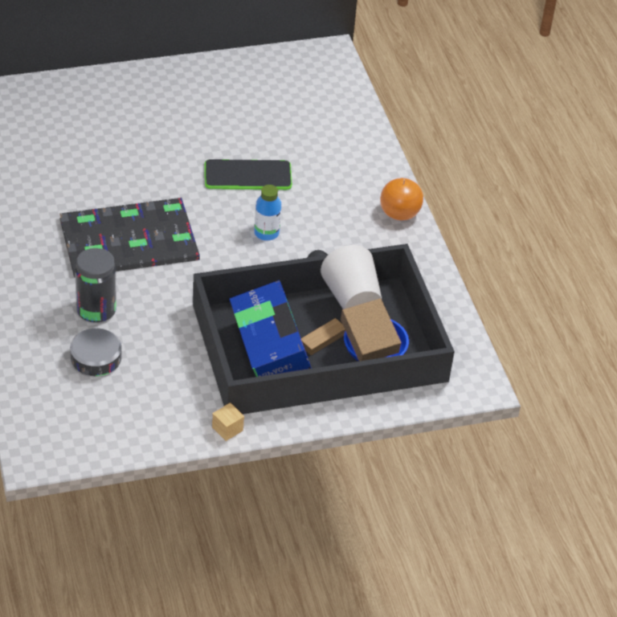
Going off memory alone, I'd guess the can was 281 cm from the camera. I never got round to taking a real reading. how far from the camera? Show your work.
Real size ≈ 8.4 cm
Edges: (70, 352), (121, 352)
Apparent size = 121 - 70 = 51 px
Focal length ≈ 1820 px
Distance from the camera = focal length × real size / apparent size = 1820 × 8.4 / 51 = 299.8 cm
